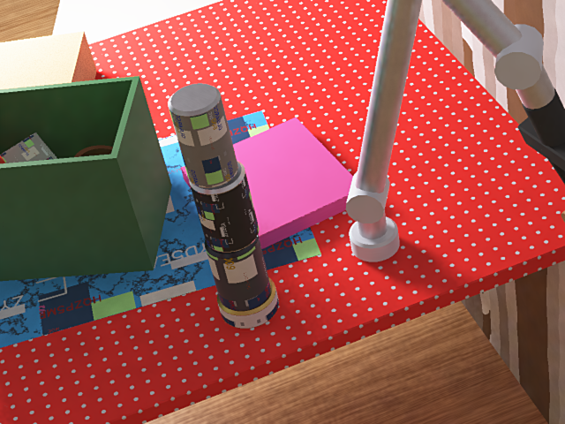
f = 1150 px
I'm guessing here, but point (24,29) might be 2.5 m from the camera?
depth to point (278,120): 2 m
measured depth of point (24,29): 3.8 m
